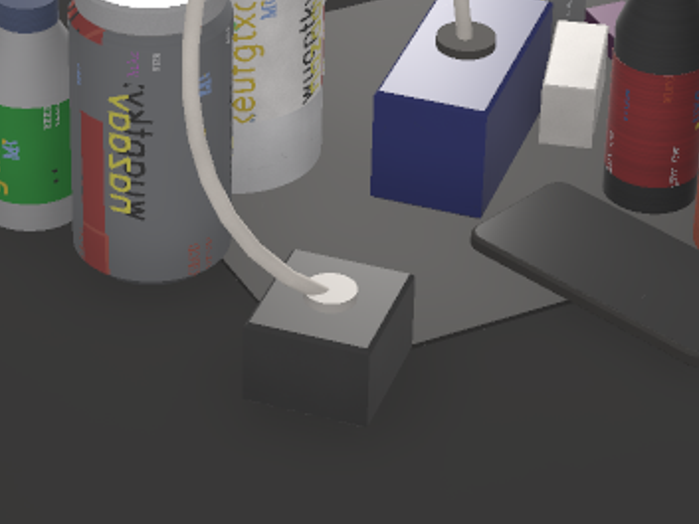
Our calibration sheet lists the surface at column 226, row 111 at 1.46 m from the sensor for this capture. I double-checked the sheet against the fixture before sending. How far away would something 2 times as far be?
2.92 m
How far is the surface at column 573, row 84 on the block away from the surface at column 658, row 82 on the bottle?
0.08 m
